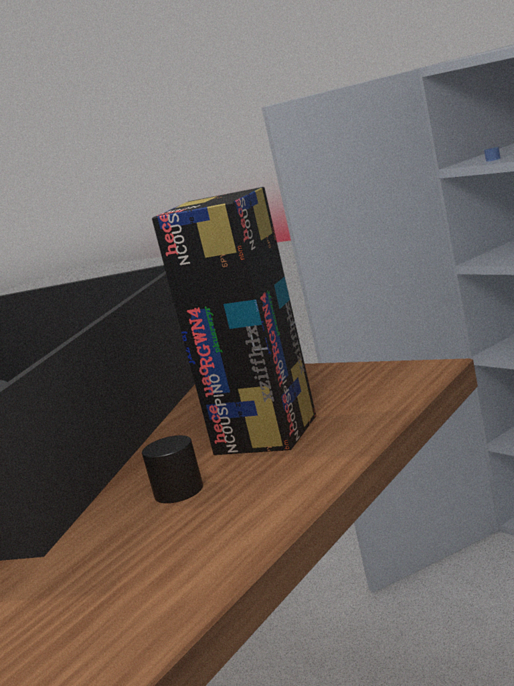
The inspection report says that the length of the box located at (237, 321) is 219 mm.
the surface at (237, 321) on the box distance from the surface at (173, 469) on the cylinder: 129 mm
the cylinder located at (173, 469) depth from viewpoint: 705 mm
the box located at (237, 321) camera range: 739 mm
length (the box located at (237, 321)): 219 mm
